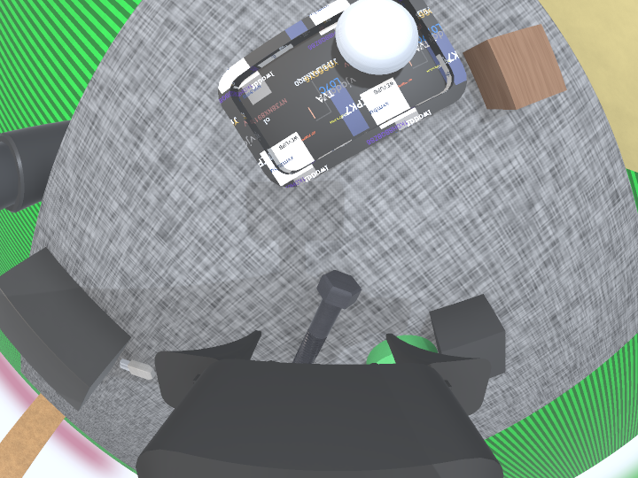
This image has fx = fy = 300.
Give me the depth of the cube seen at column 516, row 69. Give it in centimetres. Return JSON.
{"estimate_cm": 11.4}
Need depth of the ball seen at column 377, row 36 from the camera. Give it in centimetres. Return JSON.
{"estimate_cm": 11.4}
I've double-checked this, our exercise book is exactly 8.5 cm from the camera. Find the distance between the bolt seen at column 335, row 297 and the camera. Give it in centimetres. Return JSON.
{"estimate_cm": 19.2}
